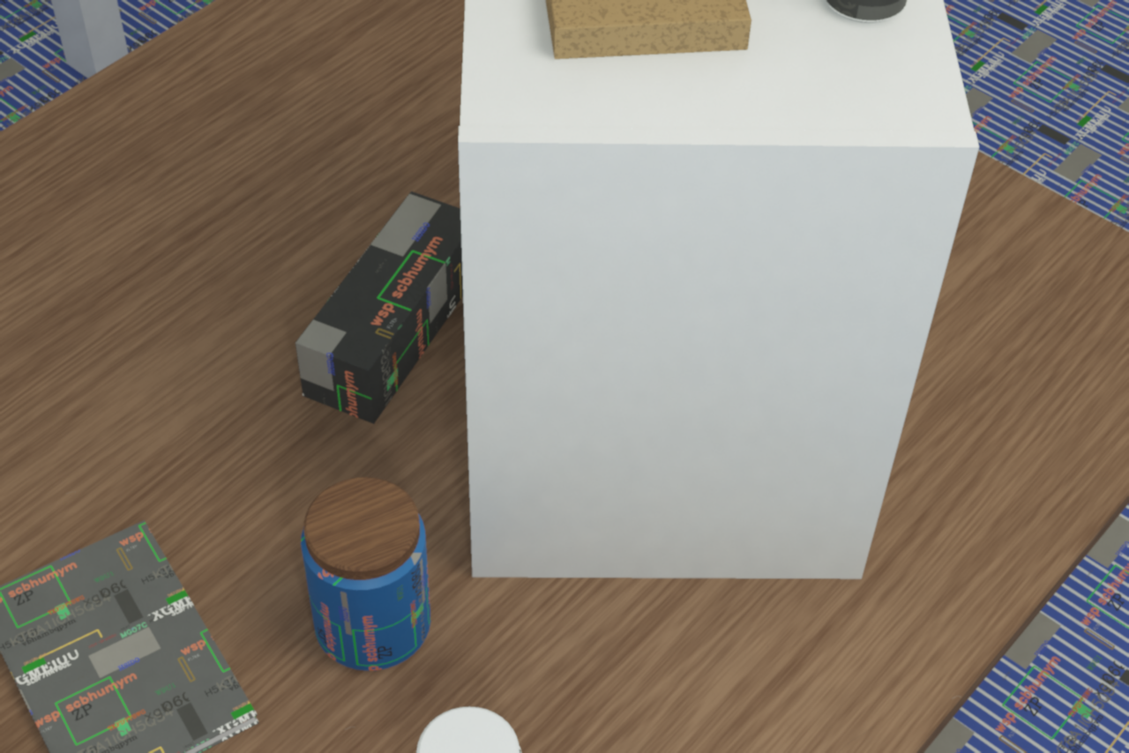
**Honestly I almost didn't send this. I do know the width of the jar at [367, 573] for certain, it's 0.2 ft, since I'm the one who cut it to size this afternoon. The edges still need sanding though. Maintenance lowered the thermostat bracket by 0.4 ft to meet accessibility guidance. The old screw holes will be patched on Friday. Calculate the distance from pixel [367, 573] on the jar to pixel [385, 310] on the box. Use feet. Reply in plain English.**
Measured point to point, pixel [367, 573] on the jar and pixel [385, 310] on the box are 0.7 ft apart.

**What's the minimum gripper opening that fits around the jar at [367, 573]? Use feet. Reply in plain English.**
For the jar at [367, 573], the width is 0.2 ft.

